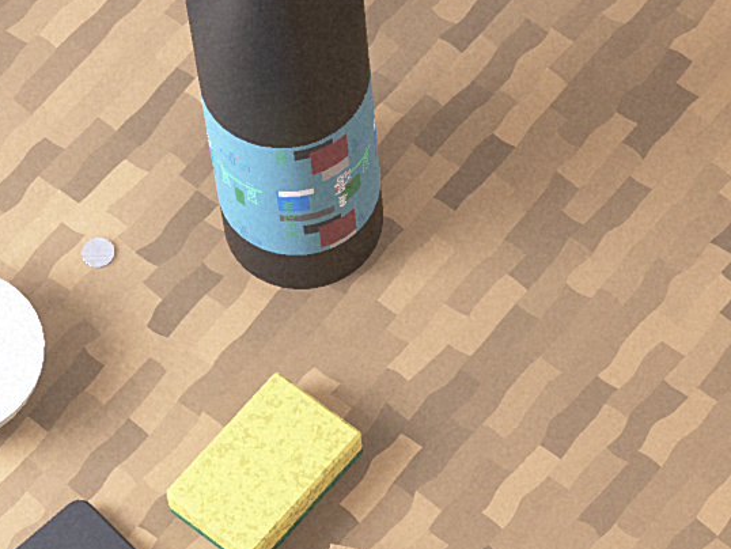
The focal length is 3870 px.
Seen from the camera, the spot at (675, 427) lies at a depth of 2.05 m.
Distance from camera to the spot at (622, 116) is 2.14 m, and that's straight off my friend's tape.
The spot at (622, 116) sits 2.14 m from the camera.
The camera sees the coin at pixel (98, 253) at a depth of 2.11 m.
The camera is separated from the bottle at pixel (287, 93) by 1.91 m.
